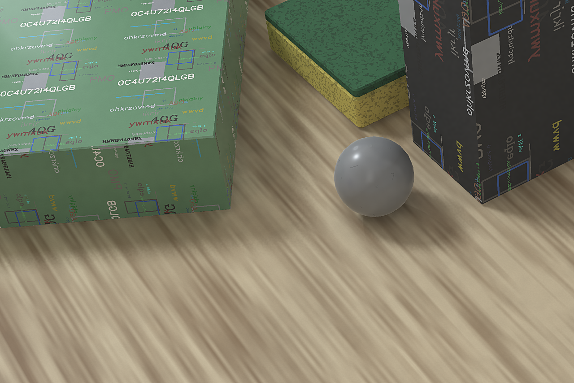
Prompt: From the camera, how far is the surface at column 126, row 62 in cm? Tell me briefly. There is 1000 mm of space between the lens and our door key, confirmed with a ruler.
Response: 84.4 cm, roughly.

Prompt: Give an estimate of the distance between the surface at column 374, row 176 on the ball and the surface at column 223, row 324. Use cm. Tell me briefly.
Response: Straight line: 10.9 cm.

